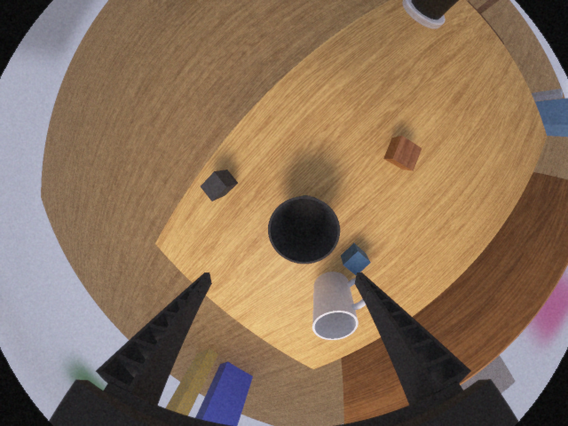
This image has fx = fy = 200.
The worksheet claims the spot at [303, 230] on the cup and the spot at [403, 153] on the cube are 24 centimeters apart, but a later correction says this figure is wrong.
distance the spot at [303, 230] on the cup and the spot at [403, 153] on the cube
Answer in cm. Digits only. 19.1
